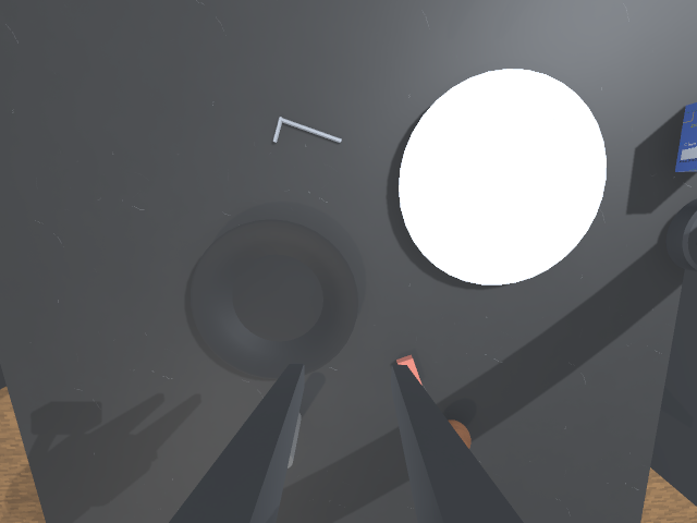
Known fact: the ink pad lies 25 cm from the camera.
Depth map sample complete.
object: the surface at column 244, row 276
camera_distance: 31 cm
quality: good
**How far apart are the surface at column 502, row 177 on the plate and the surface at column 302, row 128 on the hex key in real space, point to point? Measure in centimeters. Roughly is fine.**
21 cm.

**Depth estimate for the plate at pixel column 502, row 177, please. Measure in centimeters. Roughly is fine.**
30 cm.

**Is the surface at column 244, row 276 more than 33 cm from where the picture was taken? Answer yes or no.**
No.

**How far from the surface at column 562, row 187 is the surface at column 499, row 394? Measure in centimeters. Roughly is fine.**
24 cm.

